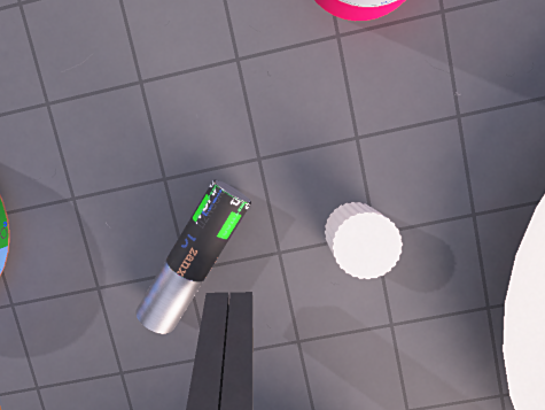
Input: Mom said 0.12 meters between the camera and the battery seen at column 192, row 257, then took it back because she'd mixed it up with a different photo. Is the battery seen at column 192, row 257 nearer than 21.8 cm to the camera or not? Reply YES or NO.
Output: YES
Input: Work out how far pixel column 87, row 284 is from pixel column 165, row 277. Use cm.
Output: 4.6 cm
